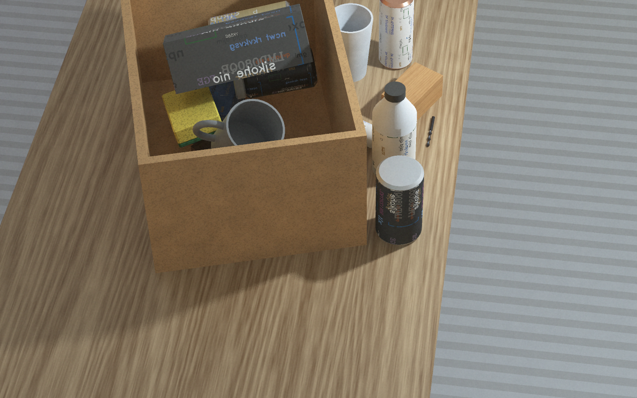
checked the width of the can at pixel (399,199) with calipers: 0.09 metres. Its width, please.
No need to estimate: it's 0.09 metres.
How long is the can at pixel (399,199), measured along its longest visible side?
It's 0.18 metres long.
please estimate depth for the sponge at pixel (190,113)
3.05 metres from the camera.
